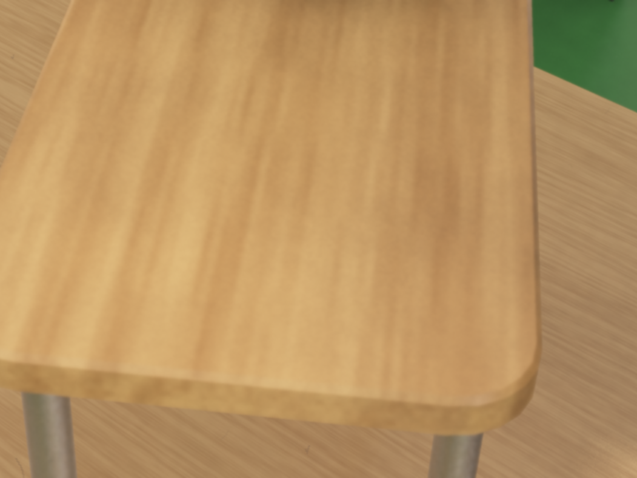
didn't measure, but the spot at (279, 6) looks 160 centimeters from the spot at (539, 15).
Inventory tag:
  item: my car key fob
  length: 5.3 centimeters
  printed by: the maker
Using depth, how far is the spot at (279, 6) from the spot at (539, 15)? ~216.1 centimeters
